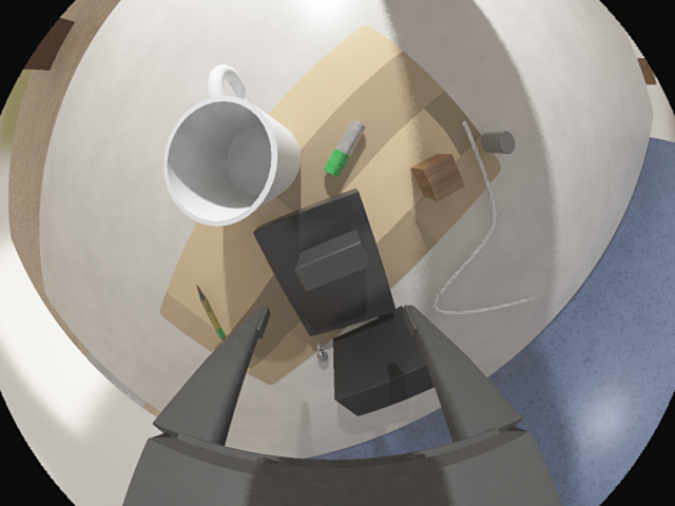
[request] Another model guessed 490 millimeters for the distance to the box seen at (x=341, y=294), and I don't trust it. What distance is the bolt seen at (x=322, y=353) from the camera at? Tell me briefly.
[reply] Measured from the camera, the bolt seen at (x=322, y=353) is 262 millimeters away.
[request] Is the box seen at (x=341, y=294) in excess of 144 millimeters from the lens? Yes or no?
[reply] yes
